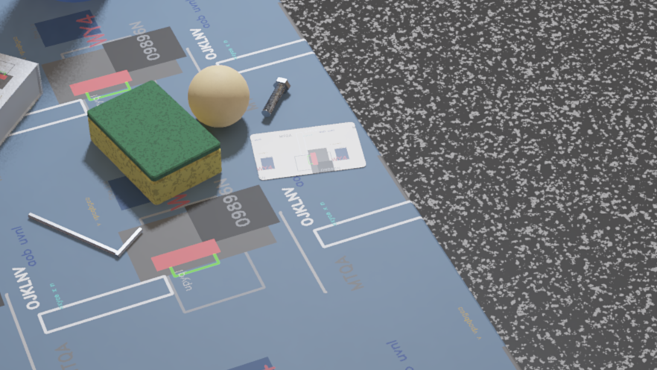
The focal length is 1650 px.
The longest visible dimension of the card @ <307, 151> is 0.09 m.
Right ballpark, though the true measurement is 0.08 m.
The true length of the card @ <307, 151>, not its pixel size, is 0.08 m.
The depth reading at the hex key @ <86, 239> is 1.17 m.
